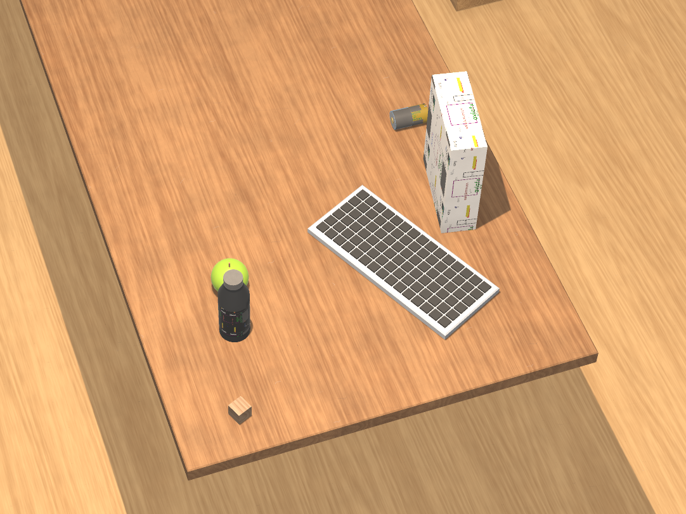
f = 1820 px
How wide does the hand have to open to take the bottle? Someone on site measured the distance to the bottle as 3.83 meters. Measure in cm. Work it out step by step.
Depth = 383.0 cm, as given
Edges: (218, 306), (249, 305)
Apparent span = sqrt((249 - 218)^2 + (306 - 305)^2) = 31 px
Actual span = depth * apparent span / focal length = 383.0 * 31 / 1820 = 6.5 cm
